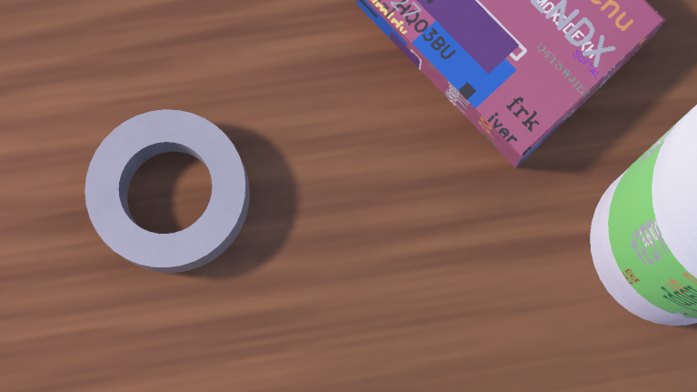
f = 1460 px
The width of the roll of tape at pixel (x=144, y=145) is 55 mm.
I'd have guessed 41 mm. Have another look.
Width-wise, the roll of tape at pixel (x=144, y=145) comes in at 55 mm.
